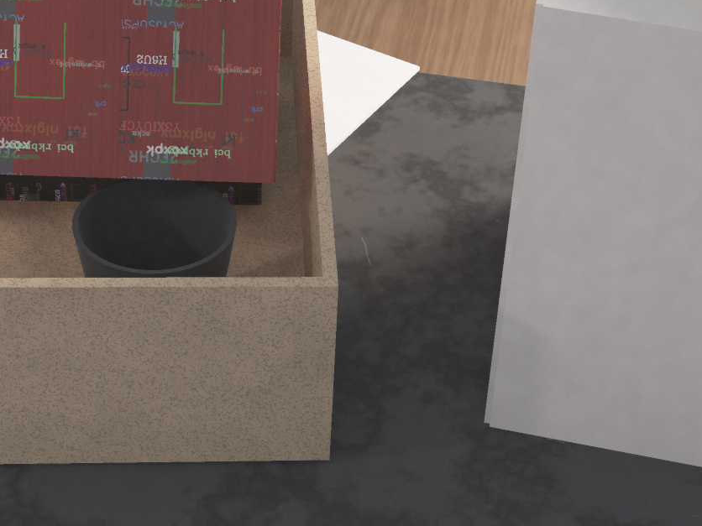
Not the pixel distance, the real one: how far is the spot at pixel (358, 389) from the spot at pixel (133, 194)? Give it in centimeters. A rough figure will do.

roughly 17cm

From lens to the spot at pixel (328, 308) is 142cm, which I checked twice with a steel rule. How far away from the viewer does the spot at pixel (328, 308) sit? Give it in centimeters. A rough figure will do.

142cm

